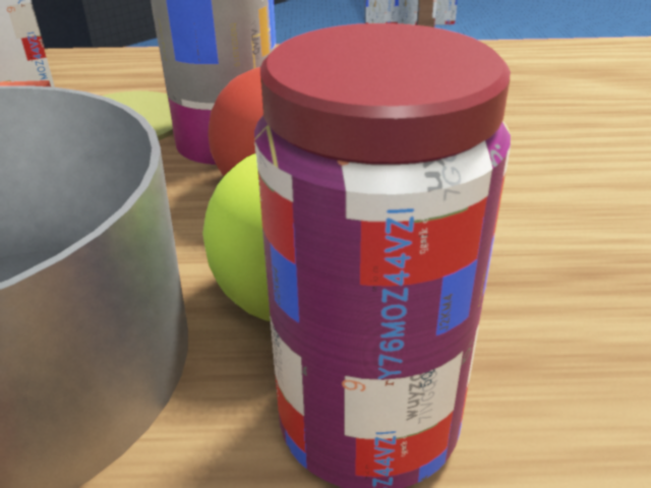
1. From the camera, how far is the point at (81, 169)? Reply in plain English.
It's roughly 0.309 metres from the lens.
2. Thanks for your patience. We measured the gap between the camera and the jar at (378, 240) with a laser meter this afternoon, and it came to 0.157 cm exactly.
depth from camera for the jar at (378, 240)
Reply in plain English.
That 0.157 cm doesn't fit this picture. I'd estimate 0.157 metres.
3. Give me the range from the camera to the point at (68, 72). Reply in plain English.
It's about 0.57 metres away.
